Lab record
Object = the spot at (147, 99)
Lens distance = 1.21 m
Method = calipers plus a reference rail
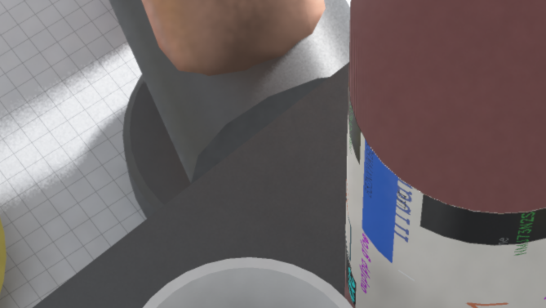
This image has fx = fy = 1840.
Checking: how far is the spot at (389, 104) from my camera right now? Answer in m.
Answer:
0.546
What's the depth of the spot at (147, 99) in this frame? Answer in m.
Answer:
1.21
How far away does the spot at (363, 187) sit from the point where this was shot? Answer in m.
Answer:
0.613
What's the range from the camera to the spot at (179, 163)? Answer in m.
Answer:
1.186
